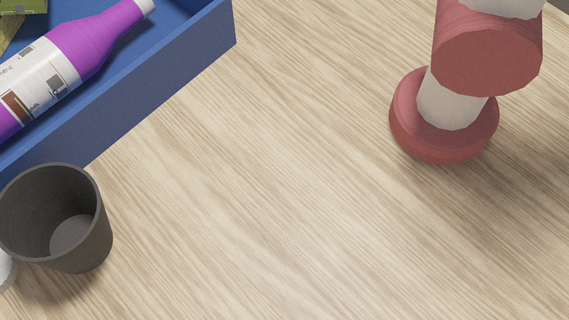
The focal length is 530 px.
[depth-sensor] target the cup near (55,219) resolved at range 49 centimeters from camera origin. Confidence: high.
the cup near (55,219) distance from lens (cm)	49
